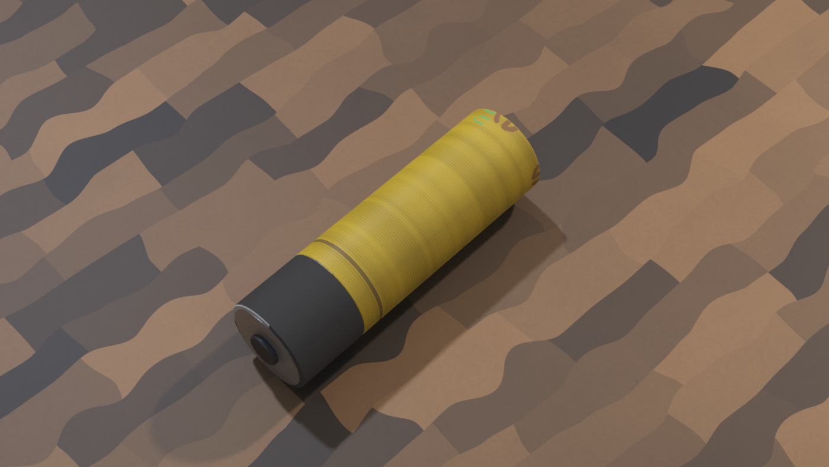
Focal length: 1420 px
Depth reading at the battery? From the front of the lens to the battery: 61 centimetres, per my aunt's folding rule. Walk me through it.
Distance ≈ 61.0 cm (your figure)
No estimate is needed, so the answer is 61.0 cm.
